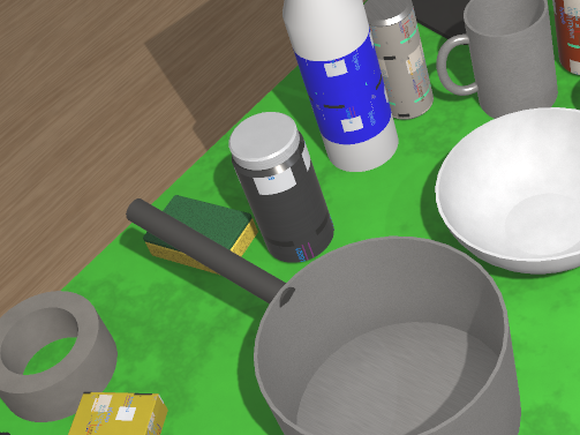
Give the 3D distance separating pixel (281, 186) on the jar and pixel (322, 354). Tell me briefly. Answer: About 6.1 inches apart.
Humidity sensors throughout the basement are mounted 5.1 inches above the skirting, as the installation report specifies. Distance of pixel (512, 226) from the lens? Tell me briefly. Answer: About 41.8 inches from the camera.
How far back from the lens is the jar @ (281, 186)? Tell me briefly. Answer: 40.3 inches or so.
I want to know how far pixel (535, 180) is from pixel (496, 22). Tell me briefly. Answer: approx 7.2 inches
